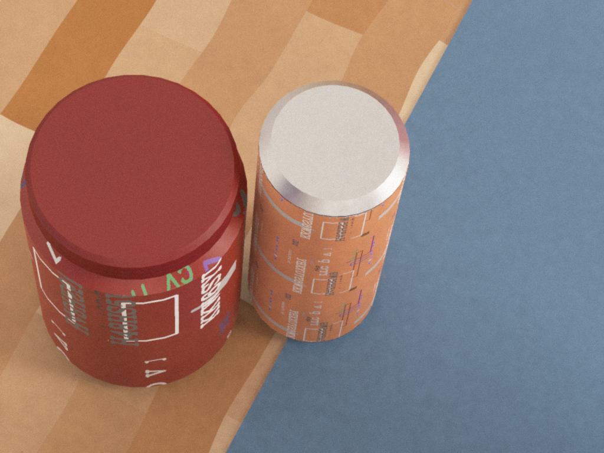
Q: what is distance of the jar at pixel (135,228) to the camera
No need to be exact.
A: 25 inches.
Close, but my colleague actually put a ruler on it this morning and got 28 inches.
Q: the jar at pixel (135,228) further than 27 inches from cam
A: Yep.
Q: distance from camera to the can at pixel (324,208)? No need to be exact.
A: 28 inches.
